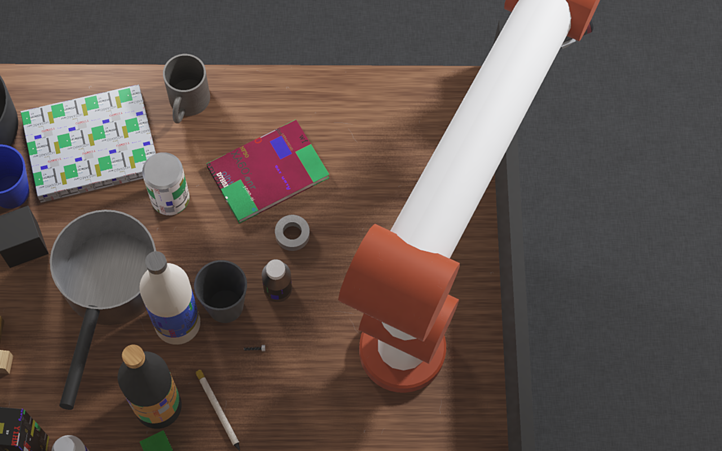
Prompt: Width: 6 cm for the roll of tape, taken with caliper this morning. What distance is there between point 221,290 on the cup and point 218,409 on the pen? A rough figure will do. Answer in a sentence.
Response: I get 21 cm.

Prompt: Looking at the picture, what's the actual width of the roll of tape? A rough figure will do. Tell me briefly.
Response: According to the information above, 6 cm.

